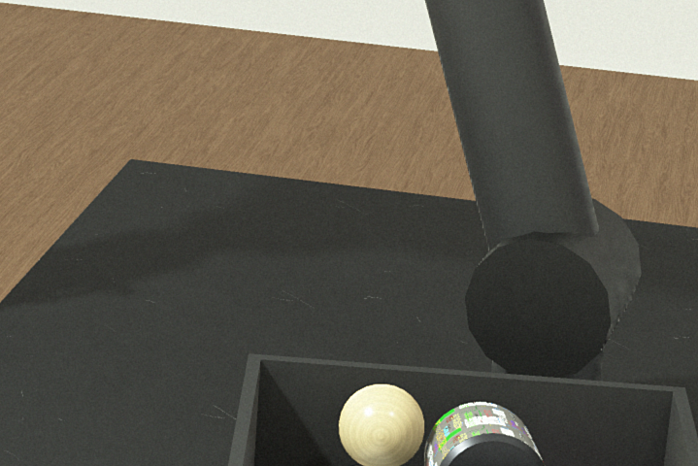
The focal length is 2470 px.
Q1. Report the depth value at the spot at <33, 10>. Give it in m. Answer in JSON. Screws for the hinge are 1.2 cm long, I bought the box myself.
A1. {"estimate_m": 6.28}

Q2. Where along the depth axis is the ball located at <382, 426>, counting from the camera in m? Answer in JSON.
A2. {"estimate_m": 1.61}

